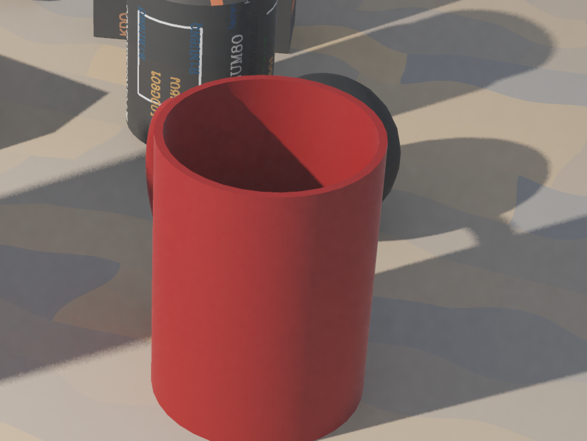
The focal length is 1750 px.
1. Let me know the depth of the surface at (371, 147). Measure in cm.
Approx. 62.1 centimetres
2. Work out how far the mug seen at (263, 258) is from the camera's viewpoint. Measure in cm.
Approx. 58.6 centimetres
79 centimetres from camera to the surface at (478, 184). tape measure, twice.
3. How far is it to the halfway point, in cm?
39.5 centimetres
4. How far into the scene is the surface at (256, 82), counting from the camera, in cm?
Approx. 63.8 centimetres
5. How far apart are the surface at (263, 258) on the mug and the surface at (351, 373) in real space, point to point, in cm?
Approx. 7.3 centimetres
